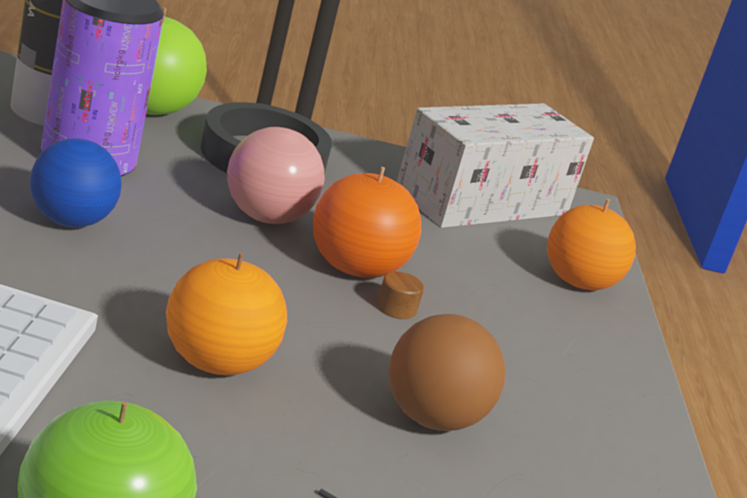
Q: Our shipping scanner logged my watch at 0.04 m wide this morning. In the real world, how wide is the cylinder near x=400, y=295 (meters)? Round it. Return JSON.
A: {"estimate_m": 0.03}
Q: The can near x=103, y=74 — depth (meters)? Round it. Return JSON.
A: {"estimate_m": 0.93}
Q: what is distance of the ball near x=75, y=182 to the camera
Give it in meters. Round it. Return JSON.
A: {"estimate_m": 0.87}
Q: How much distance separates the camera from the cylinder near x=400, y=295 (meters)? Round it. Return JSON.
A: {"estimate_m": 0.9}
